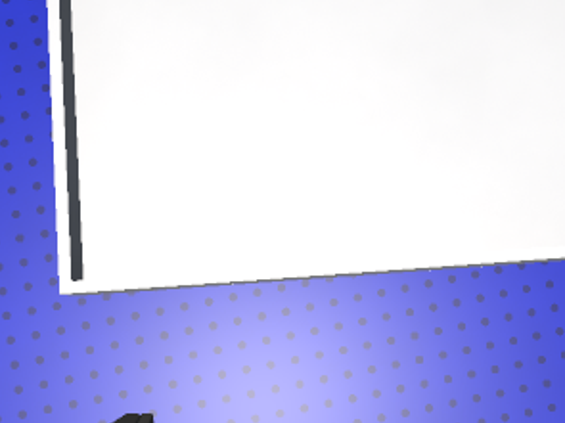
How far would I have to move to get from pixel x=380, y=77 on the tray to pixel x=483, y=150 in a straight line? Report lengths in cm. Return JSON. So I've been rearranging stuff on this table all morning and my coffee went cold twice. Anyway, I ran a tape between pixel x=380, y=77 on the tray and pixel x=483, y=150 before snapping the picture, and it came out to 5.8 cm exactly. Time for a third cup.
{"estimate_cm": 5.8}

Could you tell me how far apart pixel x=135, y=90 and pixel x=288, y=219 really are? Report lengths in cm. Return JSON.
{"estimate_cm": 9}

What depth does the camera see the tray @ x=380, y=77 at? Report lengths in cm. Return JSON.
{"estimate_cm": 34.9}

